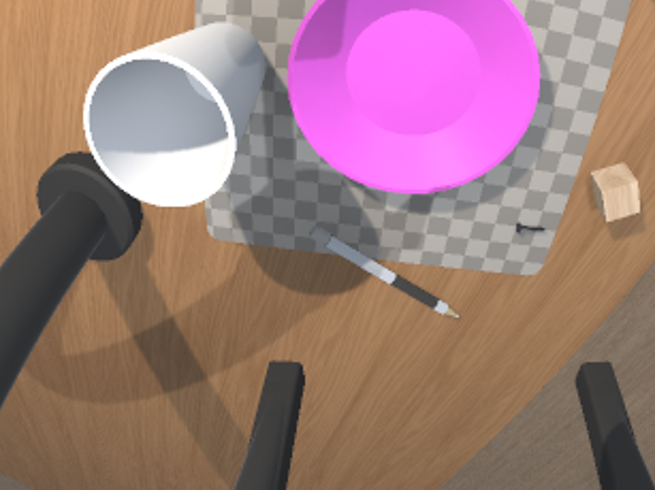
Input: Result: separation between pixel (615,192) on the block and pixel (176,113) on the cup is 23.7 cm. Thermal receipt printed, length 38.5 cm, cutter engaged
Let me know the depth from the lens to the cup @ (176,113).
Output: 24.3 cm
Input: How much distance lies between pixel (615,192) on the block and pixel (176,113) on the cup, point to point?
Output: 23.7 cm
